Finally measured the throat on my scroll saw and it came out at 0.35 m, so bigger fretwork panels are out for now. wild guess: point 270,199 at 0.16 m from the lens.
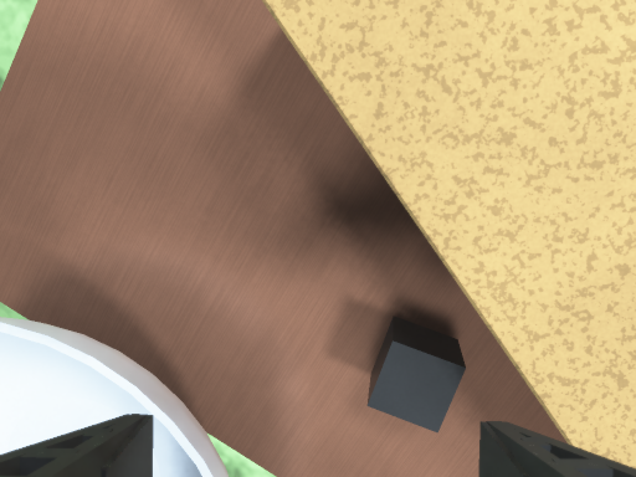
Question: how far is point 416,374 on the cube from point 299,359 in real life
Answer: 0.05 m

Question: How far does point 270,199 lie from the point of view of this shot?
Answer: 0.197 m

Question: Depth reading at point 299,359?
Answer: 0.207 m

